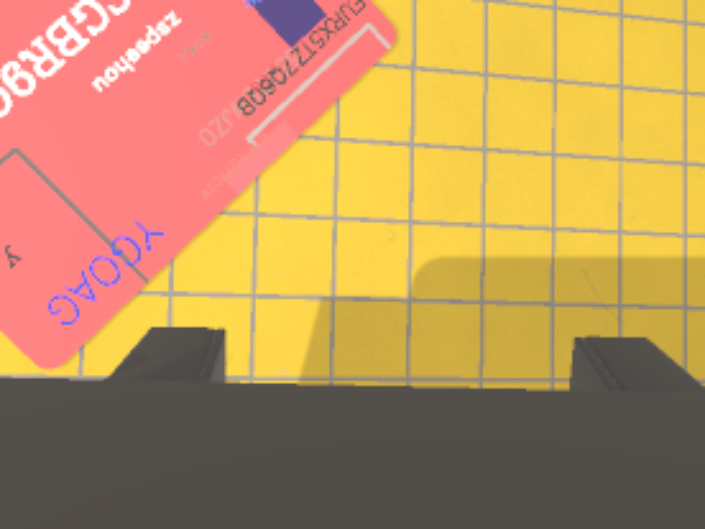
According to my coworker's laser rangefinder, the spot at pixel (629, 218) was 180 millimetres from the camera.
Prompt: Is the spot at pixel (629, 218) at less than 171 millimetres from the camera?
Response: No

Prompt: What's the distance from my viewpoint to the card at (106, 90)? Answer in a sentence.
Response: The camera is 154 millimetres from the card at (106, 90).

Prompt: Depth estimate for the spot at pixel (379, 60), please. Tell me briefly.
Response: 168 millimetres from the camera.

